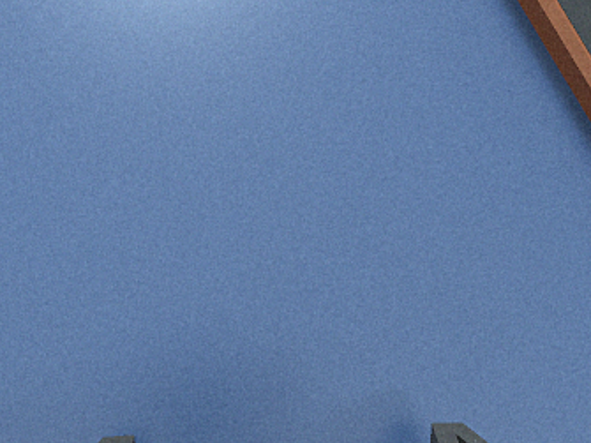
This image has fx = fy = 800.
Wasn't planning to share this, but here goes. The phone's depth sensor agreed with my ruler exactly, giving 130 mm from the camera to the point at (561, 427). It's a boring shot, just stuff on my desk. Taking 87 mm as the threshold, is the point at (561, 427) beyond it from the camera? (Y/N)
Y
